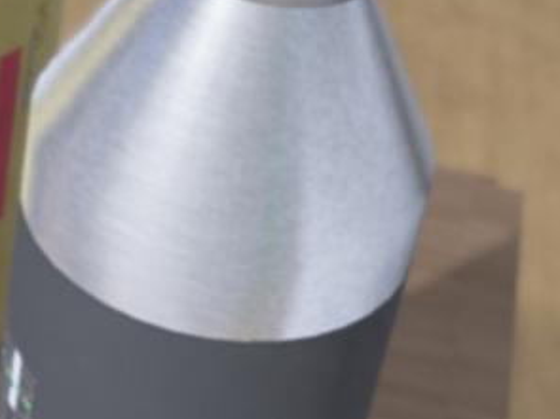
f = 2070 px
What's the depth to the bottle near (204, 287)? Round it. about 27cm
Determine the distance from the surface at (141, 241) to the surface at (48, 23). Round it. about 9cm
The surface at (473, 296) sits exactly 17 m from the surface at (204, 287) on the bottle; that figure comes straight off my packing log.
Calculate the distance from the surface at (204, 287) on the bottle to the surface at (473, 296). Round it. 17 m can't be right. It looks like about 17cm.
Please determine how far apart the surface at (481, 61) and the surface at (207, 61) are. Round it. about 245cm
